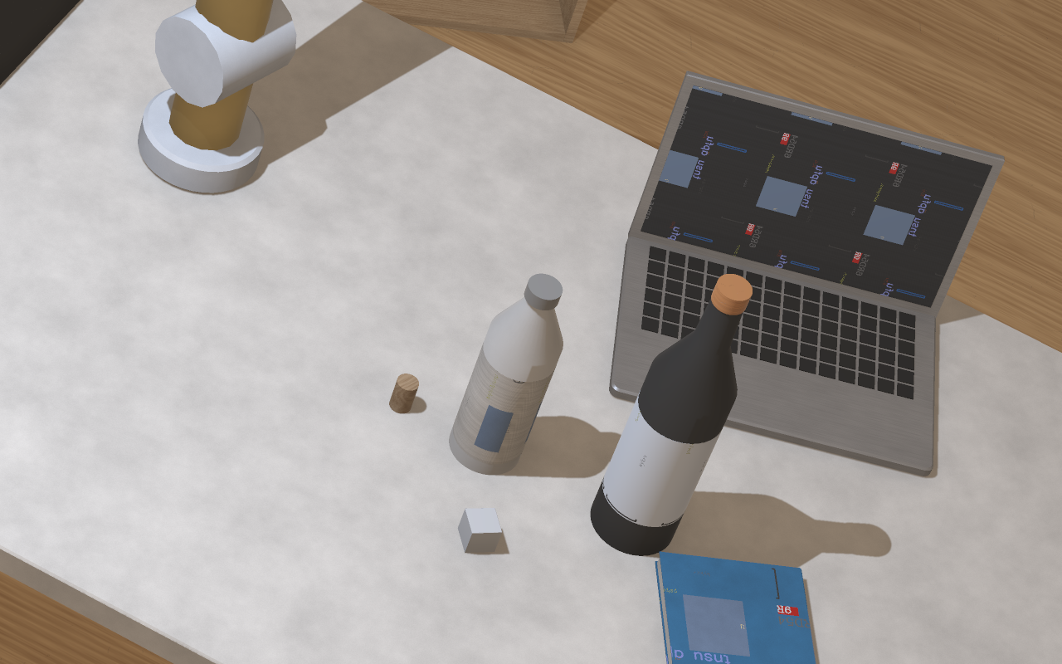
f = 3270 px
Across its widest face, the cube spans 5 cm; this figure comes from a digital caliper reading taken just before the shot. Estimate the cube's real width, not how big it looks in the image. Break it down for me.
True size ≈ 5.0 cm (as stated)
So the width is 5.0 cm.
